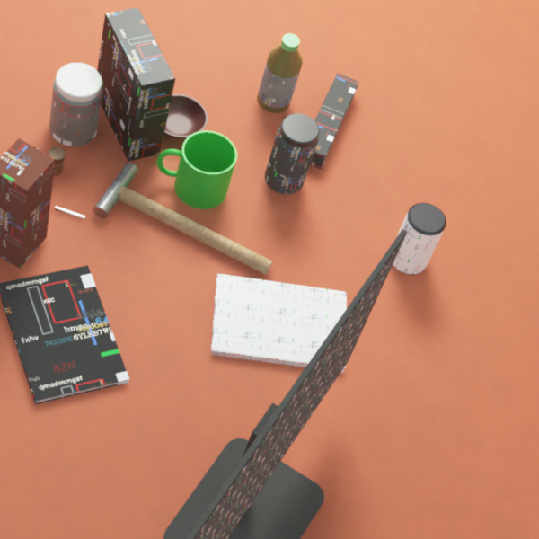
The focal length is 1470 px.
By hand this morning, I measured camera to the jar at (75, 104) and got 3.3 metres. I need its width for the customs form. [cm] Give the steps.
Depth = 330.0 cm, as given
Edge pixels: (51, 102), (99, 107)
Apparent size = sqrt((99 - 51)^2 + (107 - 102)^2) = 48 px
Physical size = depth * apparent size / focal length = 330.0 * 48 / 1470 = 10.8 cm
